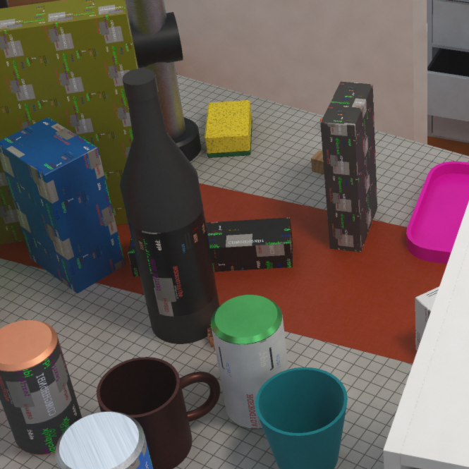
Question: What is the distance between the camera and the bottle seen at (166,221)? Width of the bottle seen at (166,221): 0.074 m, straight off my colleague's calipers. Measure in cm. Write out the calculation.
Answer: Physical span ≈ 7.4 cm (as stated)
Opposite edges: (126, 214), (201, 197)
Span in pixels = √((201 - 126)² + (214 - 197)²) = 77 px
Focal length ≈ 1070 px
Depth = focal length · physical span / span in pixels = 1070 · 7.4 / 77 = 102.8 cm
